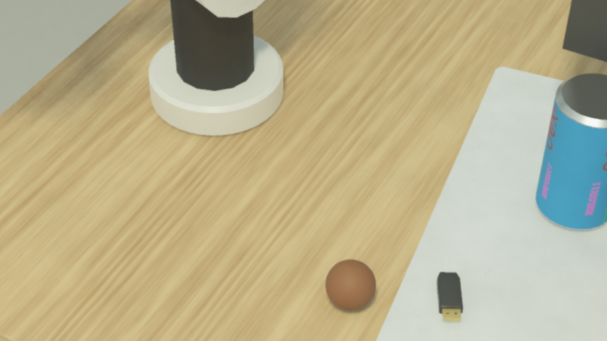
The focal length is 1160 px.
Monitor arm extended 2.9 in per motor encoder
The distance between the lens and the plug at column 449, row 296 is 35.9 in.
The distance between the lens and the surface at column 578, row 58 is 45.4 in.
